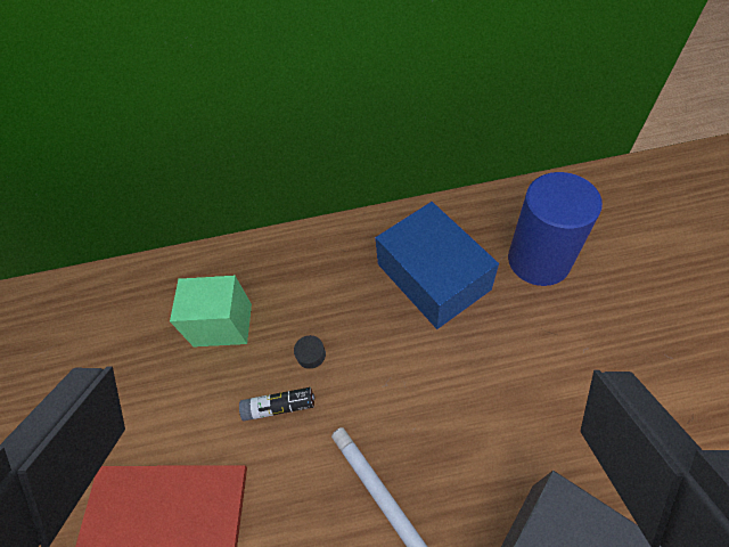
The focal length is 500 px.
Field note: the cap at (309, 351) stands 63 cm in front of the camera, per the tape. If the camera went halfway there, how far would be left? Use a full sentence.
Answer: That would be 31.5 cm.
